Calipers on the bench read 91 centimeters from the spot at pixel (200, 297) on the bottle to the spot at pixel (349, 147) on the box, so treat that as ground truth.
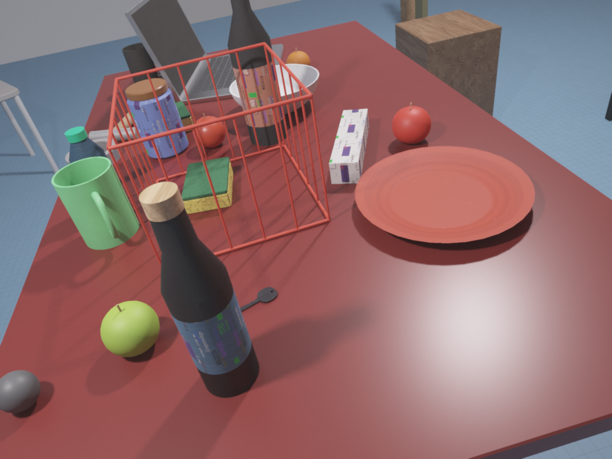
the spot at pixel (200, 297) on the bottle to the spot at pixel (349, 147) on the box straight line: 91 centimeters
